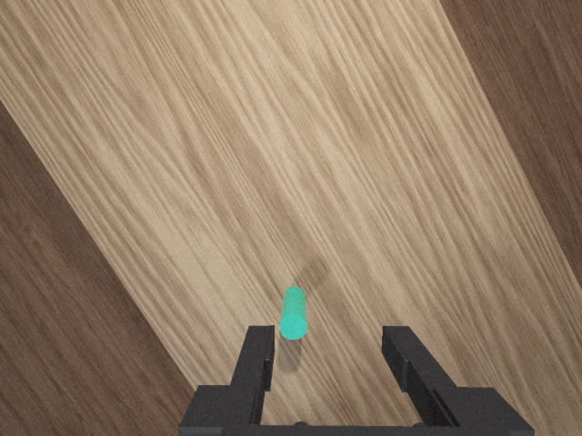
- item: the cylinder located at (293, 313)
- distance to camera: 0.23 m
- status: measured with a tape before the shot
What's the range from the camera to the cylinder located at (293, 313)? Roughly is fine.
0.23 m
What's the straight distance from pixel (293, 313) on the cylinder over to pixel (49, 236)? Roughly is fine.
1.21 m
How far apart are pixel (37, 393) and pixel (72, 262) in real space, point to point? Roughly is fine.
0.59 m
